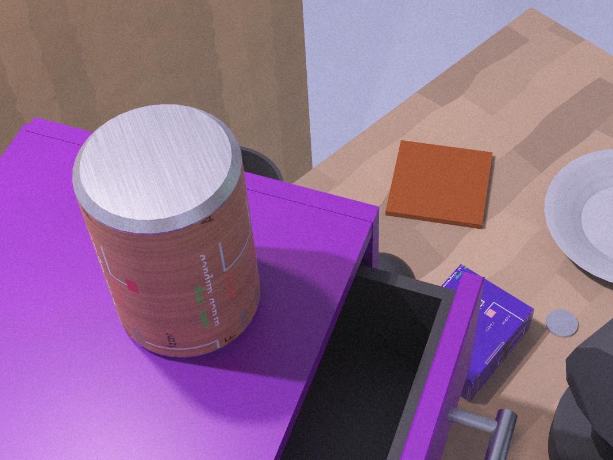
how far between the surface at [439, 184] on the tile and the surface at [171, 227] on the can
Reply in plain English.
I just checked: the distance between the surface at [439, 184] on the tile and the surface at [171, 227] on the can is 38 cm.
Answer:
38 cm, going by the figure you gave.
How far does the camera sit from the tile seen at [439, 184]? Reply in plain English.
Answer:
The camera is 70 cm from the tile seen at [439, 184].
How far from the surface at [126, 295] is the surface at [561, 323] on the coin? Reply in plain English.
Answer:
Straight line: 34 cm.
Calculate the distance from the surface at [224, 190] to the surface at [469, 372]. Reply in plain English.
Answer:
It comes to 28 cm.
